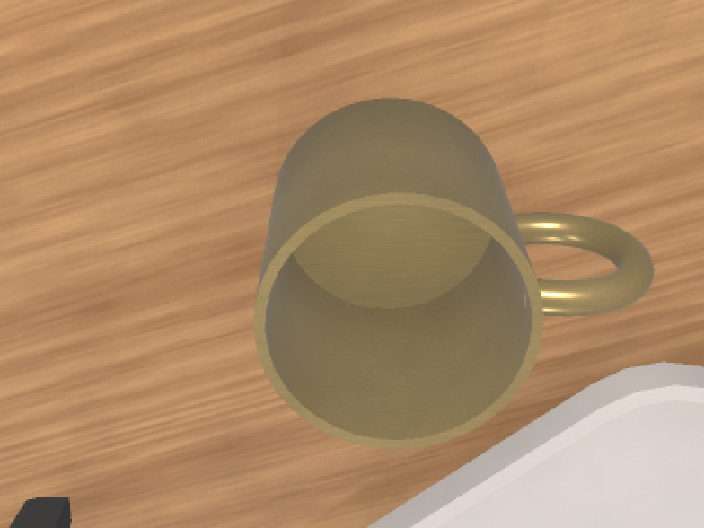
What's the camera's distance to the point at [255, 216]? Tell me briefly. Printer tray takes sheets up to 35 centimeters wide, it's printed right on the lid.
I'd estimate 36.1 centimeters.
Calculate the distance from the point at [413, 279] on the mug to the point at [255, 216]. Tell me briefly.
Roughly 5.6 centimeters.
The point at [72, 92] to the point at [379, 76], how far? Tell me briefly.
Estimated: 9.6 centimeters.
